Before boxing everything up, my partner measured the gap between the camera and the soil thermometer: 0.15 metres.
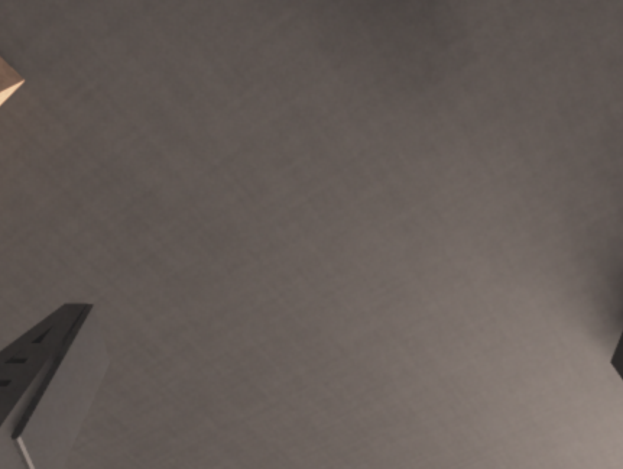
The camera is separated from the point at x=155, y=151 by 0.115 metres.
